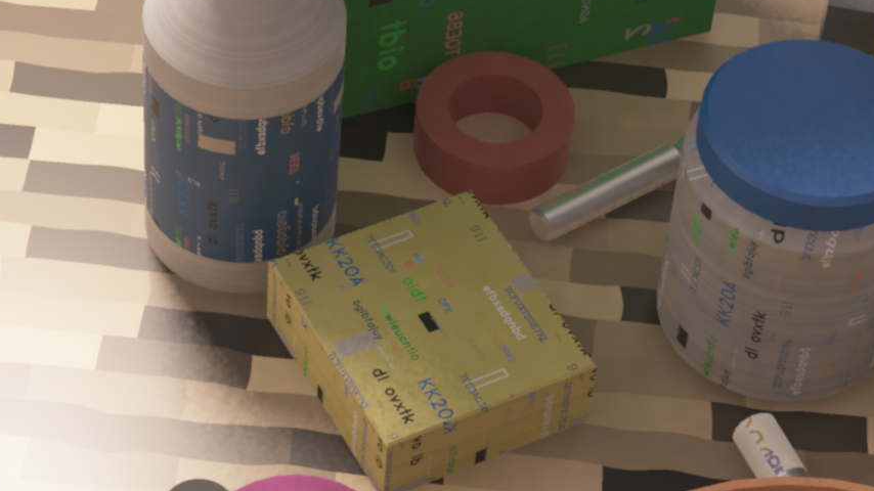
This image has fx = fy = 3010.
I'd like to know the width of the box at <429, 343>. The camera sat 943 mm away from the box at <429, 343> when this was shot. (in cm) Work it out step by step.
Distance from the camera ≈ 94.3 cm (given)
Opposite edges: (311, 386), (545, 295)
Size in the image = √((545 − 311)² + (386 − 295)²) = 251 px
Physical size = distance from the camera × size in the image / focal length = 94.3 × 251 / 3010 = 7.9 cm
